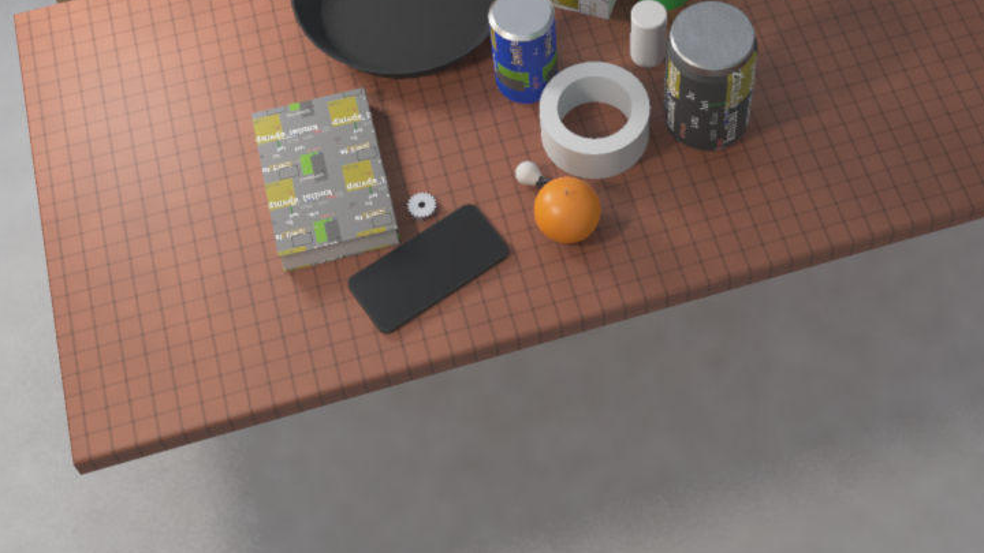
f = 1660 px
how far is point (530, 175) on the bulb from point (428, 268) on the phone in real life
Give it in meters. about 0.14 m
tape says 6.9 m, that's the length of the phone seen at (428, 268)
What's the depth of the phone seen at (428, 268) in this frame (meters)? about 1.62 m
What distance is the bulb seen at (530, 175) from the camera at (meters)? about 1.66 m
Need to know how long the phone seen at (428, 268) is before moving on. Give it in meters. I think there's been a mix-up: it looks like 0.15 m, not 6.9 m.
